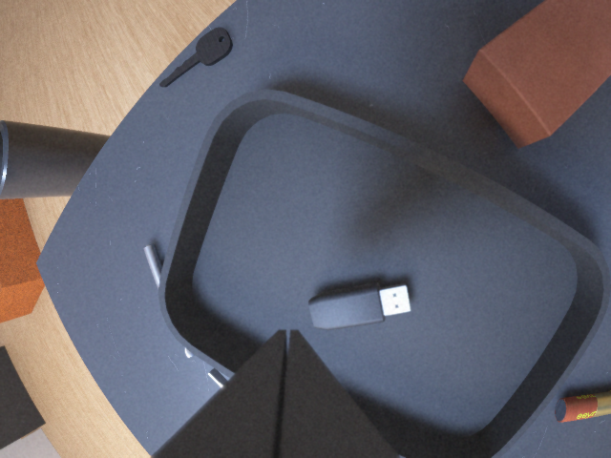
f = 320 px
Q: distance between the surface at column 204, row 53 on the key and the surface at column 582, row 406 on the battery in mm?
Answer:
290 mm.
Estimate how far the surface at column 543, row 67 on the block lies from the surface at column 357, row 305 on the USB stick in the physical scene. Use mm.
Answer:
125 mm.
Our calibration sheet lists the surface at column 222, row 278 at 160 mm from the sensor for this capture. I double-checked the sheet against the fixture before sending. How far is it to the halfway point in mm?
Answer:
80 mm.
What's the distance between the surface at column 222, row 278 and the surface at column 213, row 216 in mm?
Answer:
33 mm.
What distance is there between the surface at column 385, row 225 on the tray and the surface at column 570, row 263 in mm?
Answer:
94 mm.
